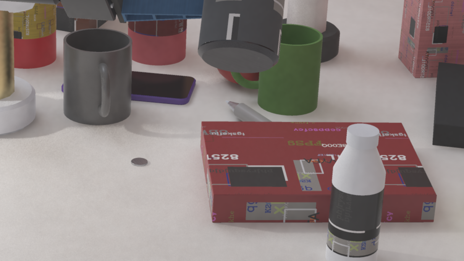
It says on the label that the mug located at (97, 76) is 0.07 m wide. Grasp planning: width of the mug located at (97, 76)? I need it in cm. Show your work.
Actual span ≈ 7.0 cm, as given
Answer: 7.0 cm
